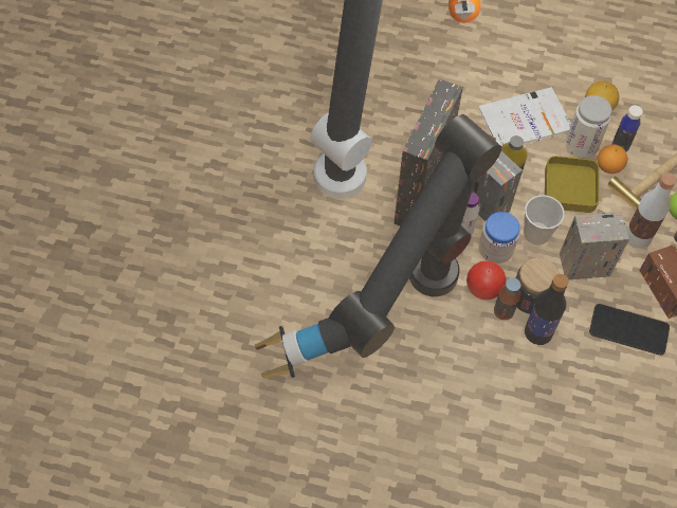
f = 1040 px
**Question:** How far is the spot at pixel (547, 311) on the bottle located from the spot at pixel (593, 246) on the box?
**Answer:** ~0.19 m.

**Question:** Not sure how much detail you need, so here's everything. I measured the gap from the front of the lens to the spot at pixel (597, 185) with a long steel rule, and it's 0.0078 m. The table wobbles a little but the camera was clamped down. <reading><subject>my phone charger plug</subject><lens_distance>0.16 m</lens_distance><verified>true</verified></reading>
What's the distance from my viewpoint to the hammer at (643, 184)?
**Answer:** ~2.33 m.

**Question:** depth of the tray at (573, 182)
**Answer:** ~2.35 m.

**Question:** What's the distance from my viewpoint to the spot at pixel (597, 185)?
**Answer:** About 2.33 m, going by the photo. Is 0.0078 m a typo?

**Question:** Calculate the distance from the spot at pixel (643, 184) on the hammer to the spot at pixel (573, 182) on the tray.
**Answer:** ~0.15 m.

